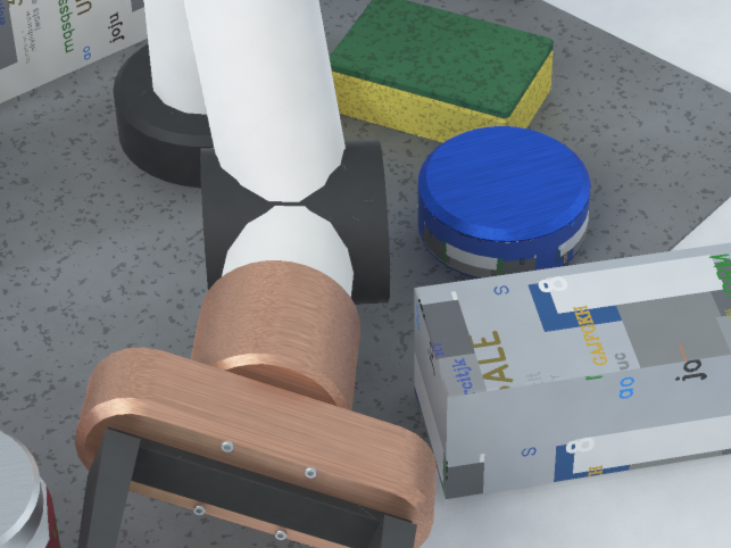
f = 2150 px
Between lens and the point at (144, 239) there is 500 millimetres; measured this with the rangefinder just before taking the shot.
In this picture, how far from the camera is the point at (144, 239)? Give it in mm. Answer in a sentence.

The stated value is 500 millimetres.

